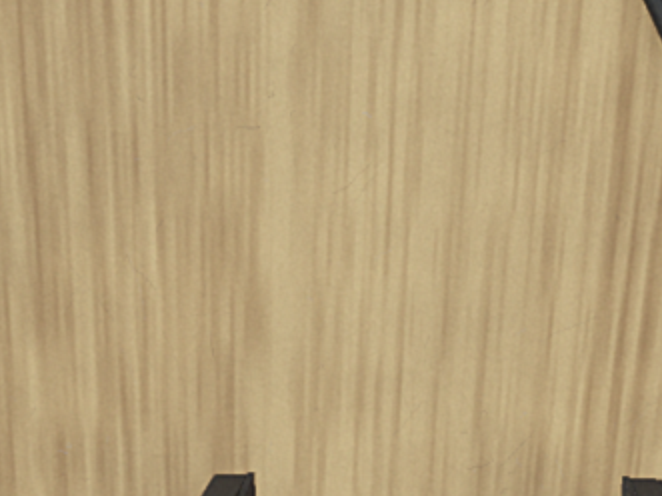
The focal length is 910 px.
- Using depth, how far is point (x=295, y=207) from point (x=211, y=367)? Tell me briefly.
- Around 5.5 cm.
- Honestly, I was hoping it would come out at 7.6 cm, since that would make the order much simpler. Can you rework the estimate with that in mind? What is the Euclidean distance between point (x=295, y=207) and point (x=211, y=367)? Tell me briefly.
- 5.5 cm or so.
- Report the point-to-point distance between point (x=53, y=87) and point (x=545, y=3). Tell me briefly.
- About 13.5 cm, straight-line.
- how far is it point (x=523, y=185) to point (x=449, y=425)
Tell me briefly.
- Approximately 7.7 cm.
